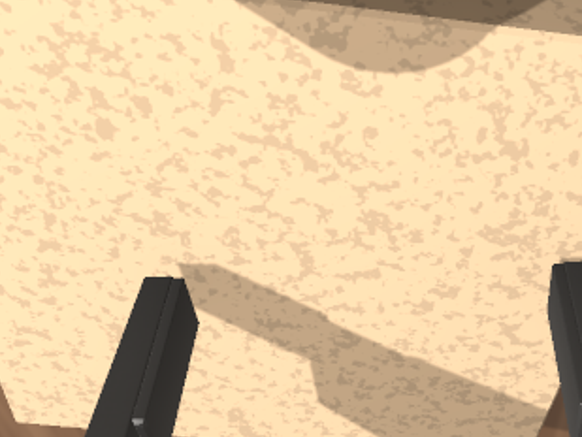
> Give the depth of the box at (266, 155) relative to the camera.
Around 12.4 cm
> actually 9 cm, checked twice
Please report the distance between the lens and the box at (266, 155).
9 cm
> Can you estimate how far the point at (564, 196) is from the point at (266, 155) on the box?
Around 3.5 cm
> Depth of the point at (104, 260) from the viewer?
Around 10.8 cm
